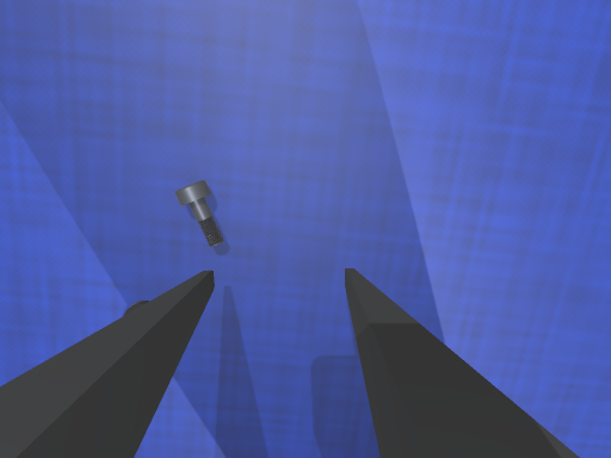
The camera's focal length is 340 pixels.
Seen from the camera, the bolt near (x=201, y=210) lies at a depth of 4.6 inches.
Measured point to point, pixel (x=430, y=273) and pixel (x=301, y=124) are 3 inches apart.
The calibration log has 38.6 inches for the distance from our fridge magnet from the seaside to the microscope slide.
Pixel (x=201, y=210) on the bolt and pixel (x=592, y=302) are 6.3 inches apart.
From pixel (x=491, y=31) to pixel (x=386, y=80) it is 1.5 inches.
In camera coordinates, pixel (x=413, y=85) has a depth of 4.6 inches.
